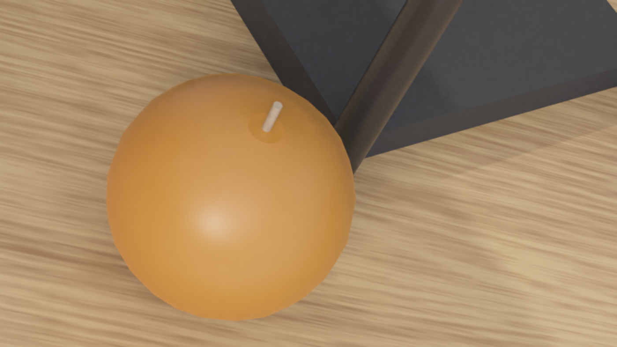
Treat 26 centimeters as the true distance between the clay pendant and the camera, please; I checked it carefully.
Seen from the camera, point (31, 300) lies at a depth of 34 centimeters.
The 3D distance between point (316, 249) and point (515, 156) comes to 15 centimeters.
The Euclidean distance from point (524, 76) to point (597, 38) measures 5 centimeters.
